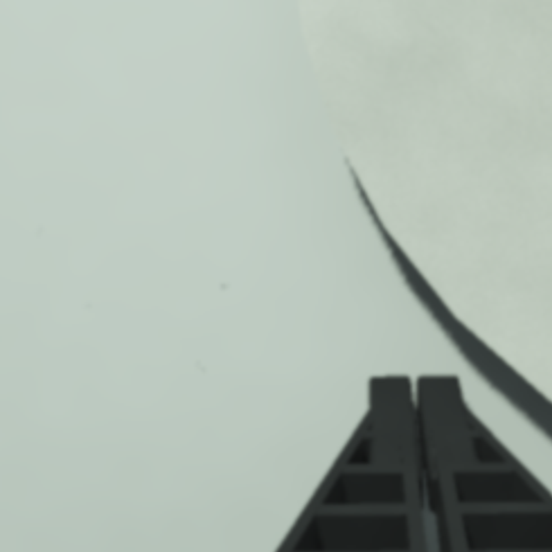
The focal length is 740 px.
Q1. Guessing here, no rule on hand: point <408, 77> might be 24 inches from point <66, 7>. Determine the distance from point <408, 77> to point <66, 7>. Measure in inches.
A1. 3.7 inches

